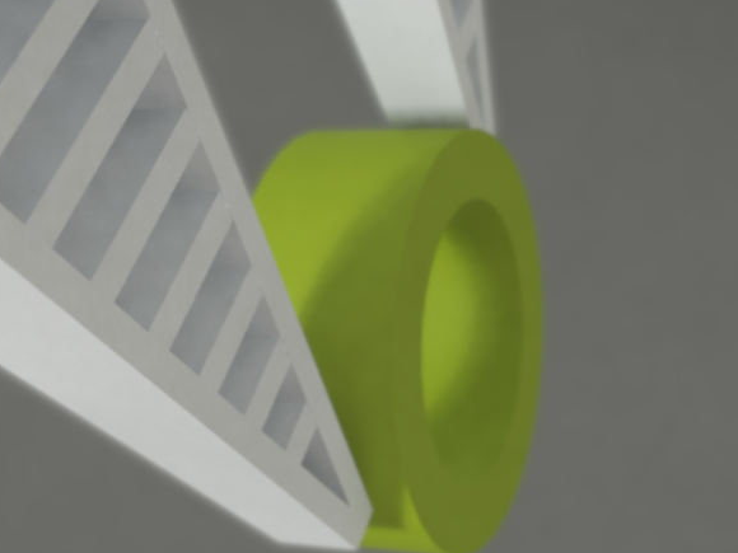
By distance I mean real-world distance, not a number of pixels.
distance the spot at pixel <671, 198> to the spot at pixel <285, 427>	33 cm
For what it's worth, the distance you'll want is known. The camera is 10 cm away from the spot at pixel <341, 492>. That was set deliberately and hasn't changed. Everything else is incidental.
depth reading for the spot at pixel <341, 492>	10 cm
